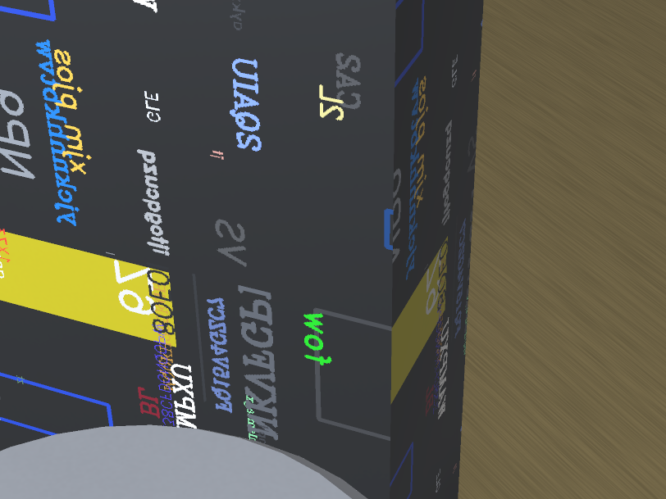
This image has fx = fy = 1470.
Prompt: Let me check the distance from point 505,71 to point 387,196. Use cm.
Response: 26.5

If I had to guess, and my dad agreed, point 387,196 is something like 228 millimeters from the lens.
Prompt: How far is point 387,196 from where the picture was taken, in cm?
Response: 21.8

